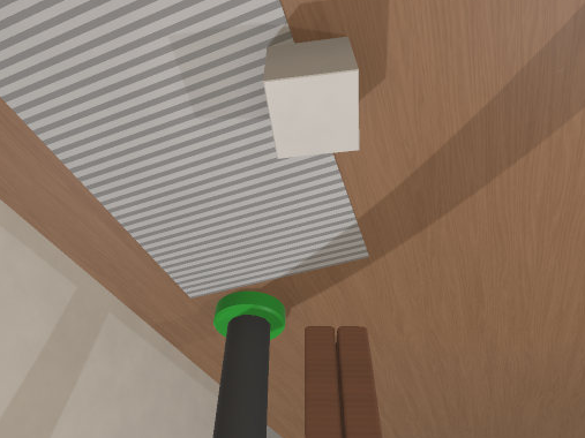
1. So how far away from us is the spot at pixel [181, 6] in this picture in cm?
24.8 cm
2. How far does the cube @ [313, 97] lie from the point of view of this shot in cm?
23.3 cm
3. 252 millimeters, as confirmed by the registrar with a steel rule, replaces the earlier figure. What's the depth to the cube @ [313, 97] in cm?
25.2 cm
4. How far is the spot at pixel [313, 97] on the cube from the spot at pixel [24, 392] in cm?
63.3 cm
